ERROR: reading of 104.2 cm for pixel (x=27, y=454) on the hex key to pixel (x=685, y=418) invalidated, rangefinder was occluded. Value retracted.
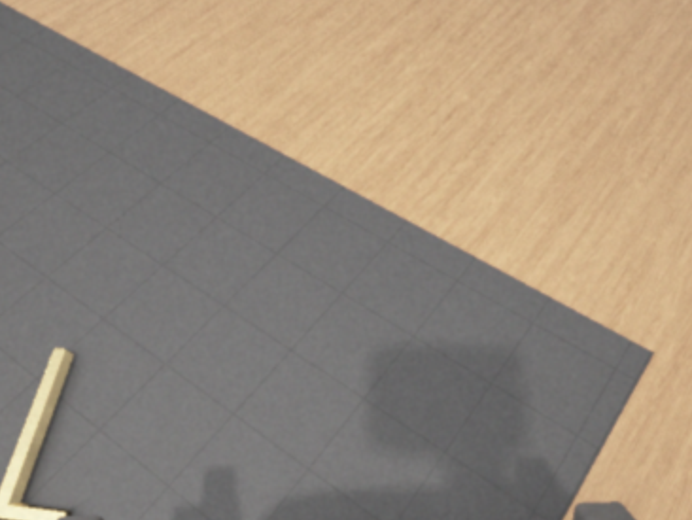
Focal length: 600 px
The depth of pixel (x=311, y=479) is 20 cm.
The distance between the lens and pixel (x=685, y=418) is 124.6 cm.
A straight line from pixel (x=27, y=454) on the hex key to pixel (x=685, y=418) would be 134.7 cm long.
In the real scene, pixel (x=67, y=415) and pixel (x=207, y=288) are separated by 7.6 cm, point to point.
